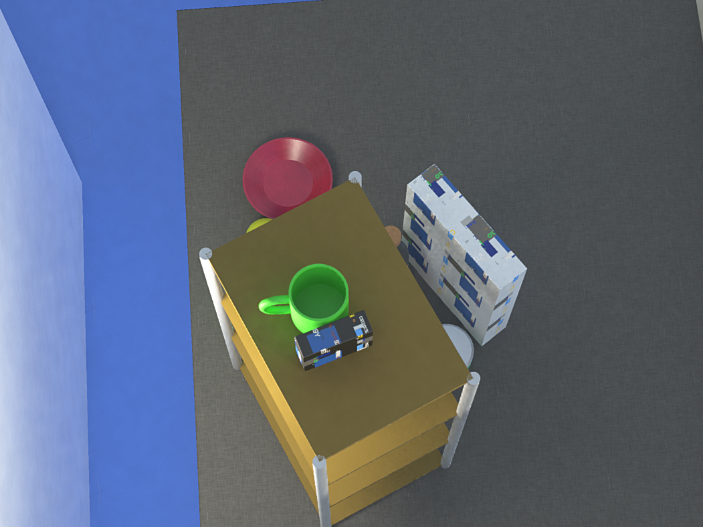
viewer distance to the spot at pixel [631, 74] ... 8.4 feet
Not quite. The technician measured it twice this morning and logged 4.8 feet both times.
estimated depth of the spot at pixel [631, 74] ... 4.8 feet
